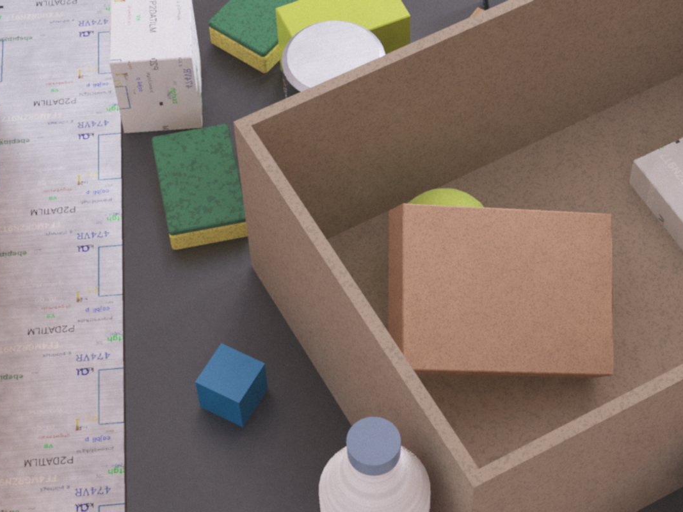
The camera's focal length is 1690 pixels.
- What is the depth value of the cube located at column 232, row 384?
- Maybe 1141 mm.
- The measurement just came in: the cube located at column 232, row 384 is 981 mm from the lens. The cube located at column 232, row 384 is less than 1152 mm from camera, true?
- yes
